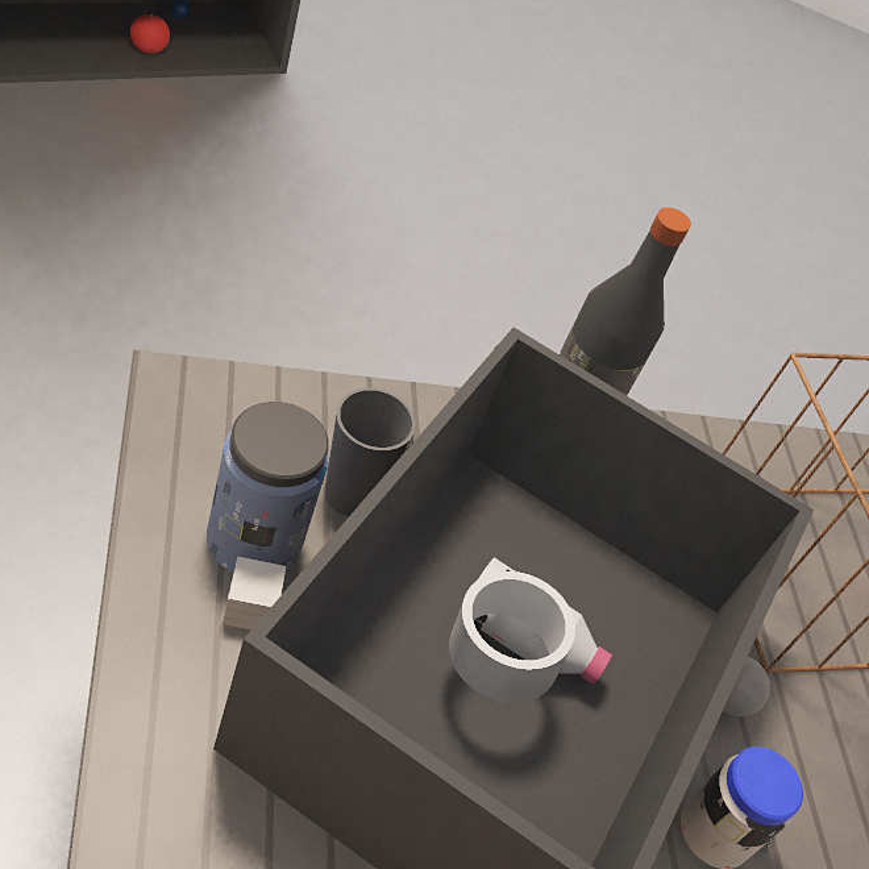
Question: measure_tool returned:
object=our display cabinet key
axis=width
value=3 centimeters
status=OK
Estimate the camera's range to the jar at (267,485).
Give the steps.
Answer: Physical span ≈ 8.1 cm
Endpoints: (217, 478), (316, 499)
Span in the image = √((316 - 217)² + (499 - 478)²) = 101 px
Focal length ≈ 1210 px
Depth = focal length · physical span / span in the image = 1210 · 8.1 / 101 = 97.0 cm
